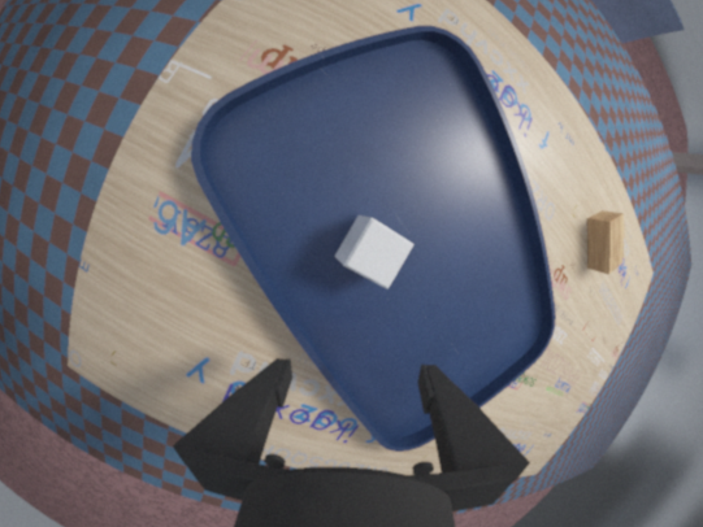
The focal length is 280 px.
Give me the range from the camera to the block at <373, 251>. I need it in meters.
0.123 metres

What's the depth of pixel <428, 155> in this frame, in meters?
0.145 metres

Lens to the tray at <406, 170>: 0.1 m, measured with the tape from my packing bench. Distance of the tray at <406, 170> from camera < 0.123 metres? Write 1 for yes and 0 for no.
1

